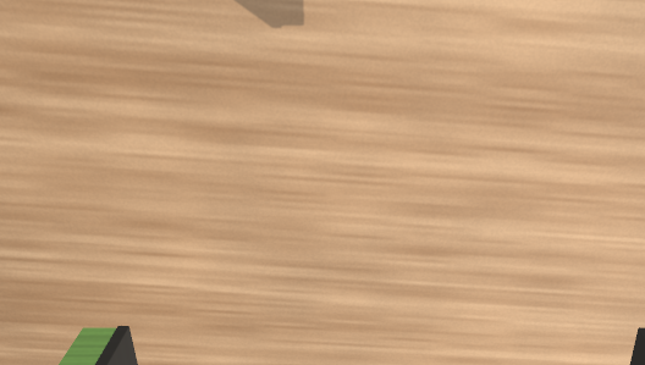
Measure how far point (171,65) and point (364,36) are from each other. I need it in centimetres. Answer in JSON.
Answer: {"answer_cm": 4.8}
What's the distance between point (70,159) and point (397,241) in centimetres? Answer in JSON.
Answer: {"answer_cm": 9.1}
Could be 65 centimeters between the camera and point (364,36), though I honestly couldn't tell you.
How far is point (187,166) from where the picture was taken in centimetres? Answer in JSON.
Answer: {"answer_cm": 17}
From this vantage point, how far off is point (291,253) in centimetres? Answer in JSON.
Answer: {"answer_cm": 18.1}
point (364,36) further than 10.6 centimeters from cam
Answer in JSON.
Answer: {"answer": true}
